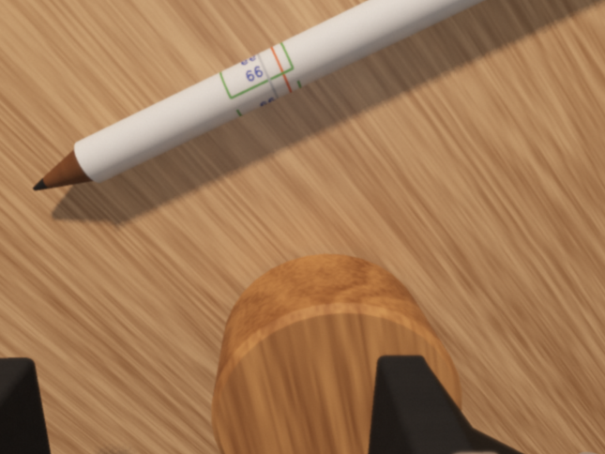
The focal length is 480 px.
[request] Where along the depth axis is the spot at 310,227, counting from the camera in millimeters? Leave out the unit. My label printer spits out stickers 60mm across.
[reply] 109
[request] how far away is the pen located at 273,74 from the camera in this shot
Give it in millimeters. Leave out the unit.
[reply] 90
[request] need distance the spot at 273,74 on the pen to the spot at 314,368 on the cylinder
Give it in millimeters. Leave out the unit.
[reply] 55
